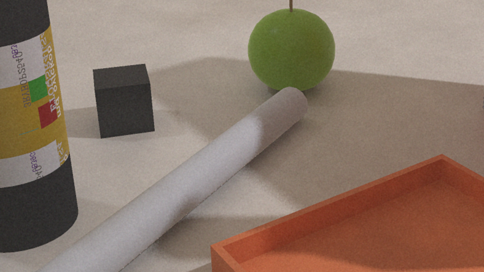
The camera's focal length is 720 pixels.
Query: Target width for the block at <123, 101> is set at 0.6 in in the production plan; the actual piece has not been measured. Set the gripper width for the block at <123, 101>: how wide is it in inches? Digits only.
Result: 1.5
